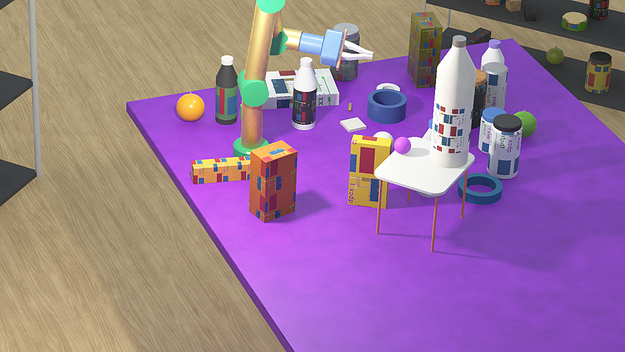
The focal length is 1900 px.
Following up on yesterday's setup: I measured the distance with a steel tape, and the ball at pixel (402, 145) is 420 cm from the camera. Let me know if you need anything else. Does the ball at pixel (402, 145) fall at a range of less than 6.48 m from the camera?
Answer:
Yes.
